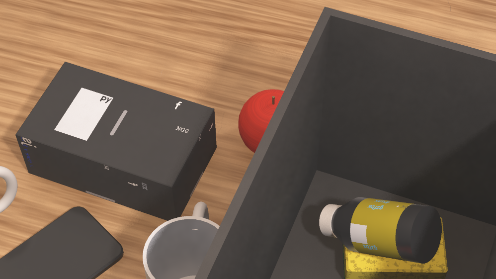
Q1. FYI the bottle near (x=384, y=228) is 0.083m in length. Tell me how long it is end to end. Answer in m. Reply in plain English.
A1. It's 0.083m long.

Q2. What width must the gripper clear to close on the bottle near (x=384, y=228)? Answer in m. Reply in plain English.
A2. 0.036m wide.

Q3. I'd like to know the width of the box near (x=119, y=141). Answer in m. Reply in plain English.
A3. 0.086m wide.

